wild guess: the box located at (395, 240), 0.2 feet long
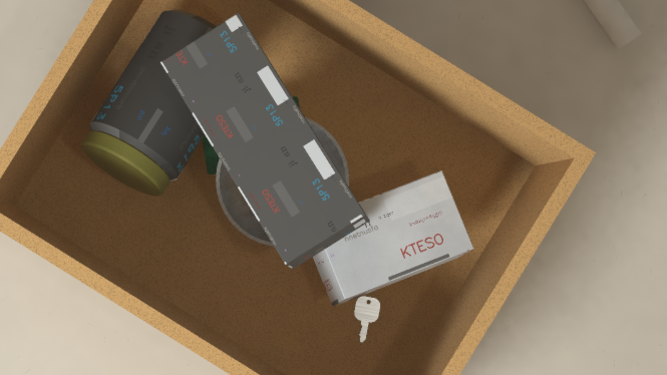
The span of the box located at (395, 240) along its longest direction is 0.4 feet.
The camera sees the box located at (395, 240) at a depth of 5.6 feet.
